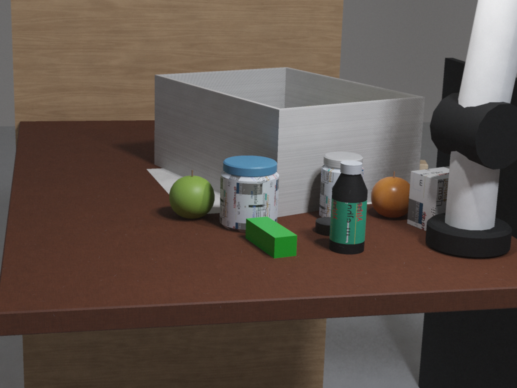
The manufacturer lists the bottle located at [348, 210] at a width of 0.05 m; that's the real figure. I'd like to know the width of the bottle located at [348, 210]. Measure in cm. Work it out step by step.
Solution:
Actual span ~ 5.0 cm, as given
Answer: 5.0 cm
